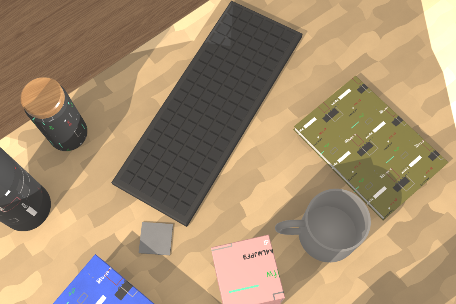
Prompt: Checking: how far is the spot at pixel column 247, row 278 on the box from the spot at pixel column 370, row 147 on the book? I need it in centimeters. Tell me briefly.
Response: roughly 34 centimeters

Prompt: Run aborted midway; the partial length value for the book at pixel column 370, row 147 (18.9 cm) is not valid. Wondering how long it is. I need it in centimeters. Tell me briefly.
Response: I'd say 18.6 centimeters.

